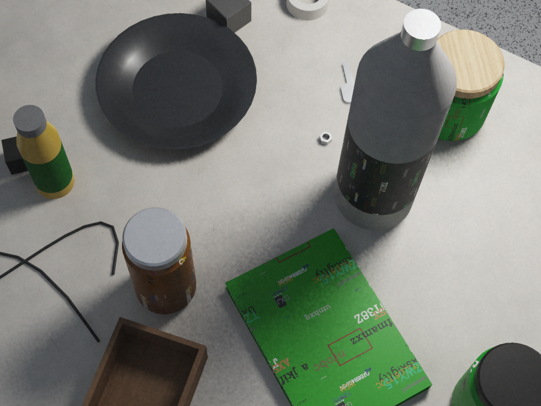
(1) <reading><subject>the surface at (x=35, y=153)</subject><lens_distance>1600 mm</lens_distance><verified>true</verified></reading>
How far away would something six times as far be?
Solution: That comes to 9600 mm.
